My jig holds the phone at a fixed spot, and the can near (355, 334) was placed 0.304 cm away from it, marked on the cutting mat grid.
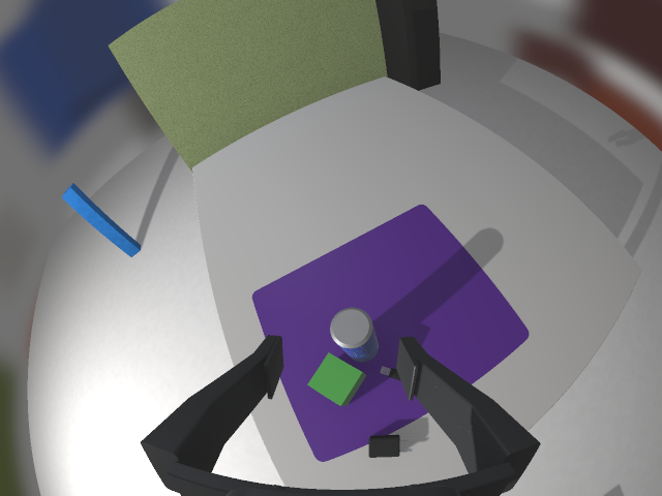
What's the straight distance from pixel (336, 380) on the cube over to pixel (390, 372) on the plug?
0.091m.
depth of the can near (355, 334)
I think there's been a mix-up: it looks like 0.304m, not 0.304 cm.
